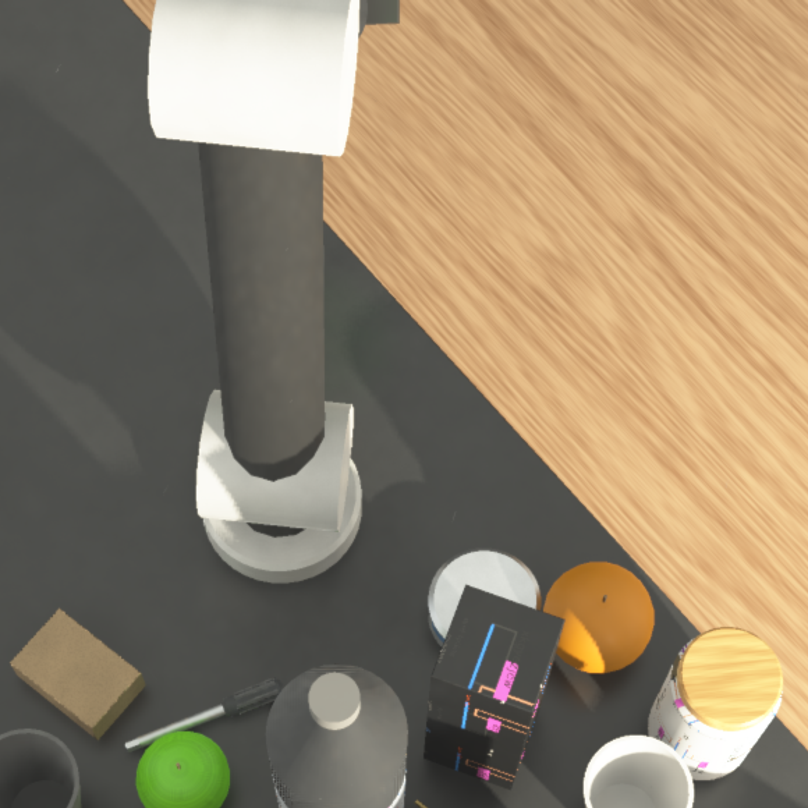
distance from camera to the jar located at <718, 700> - 1.27 m
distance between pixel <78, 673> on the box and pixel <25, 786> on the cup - 0.09 m
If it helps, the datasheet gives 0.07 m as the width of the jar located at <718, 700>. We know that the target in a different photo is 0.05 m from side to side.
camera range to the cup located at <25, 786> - 1.29 m
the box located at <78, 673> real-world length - 0.08 m
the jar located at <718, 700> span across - 0.07 m
